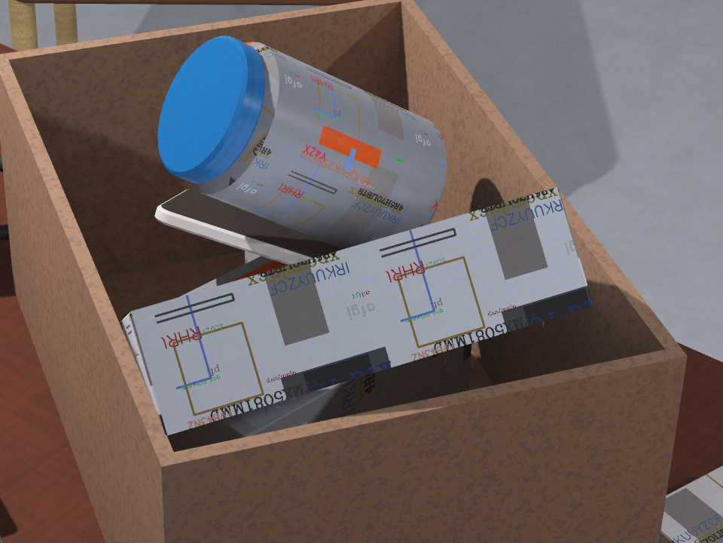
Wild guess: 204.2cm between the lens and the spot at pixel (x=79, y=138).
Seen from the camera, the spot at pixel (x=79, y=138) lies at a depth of 123.4cm.
